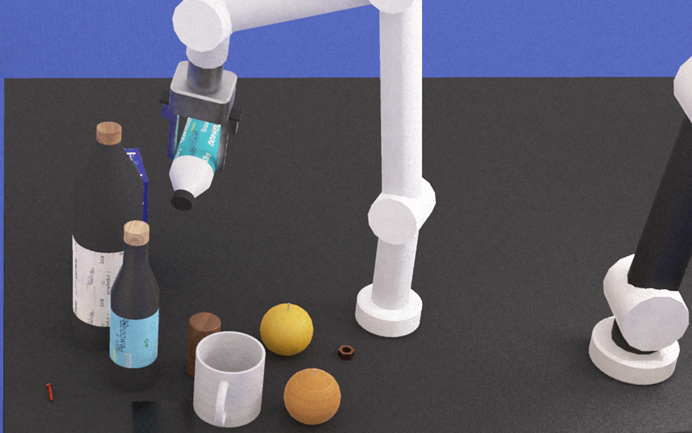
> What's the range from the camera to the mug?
6 feet
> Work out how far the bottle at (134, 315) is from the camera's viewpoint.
6.1 feet
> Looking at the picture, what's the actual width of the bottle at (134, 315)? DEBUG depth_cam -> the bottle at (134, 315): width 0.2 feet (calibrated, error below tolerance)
0.2 feet
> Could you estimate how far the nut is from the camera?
6.9 feet
